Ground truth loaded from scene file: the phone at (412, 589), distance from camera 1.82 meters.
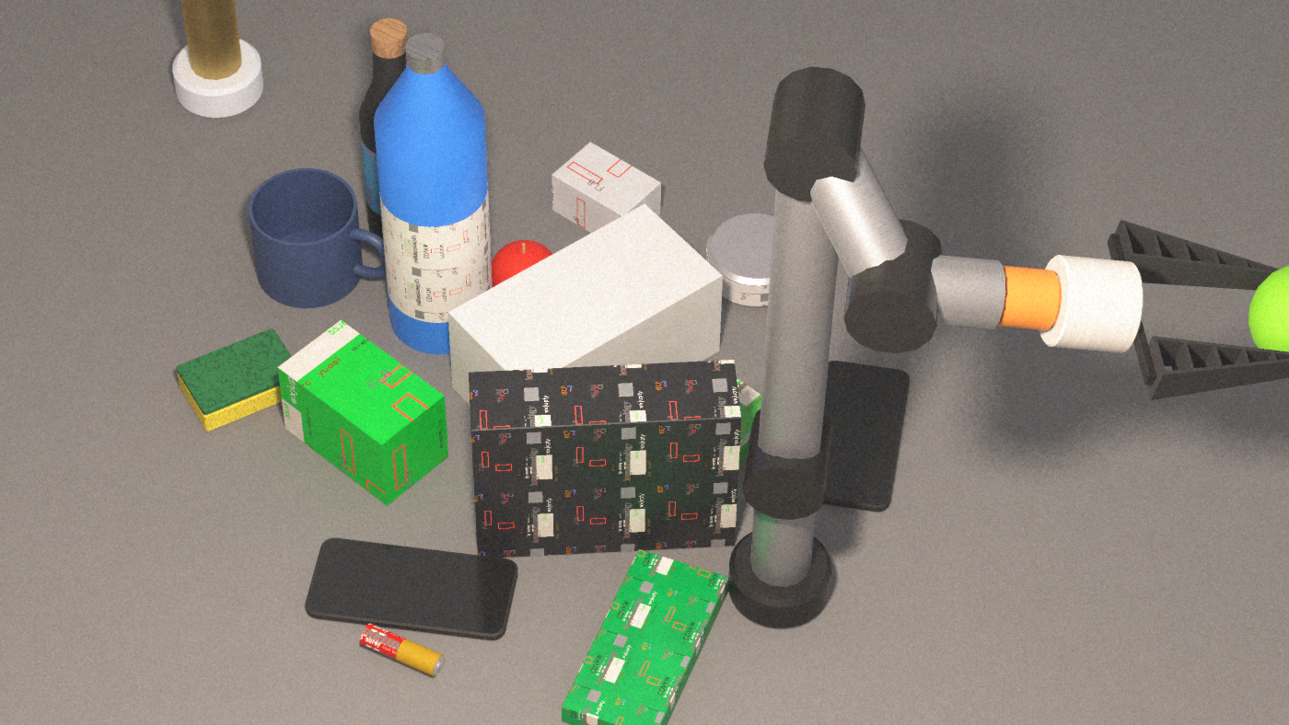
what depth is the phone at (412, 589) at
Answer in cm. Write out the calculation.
Distance from the camera ≈ 182.0 cm (from the question)
No estimate is needed, so the answer is 182.0 cm.
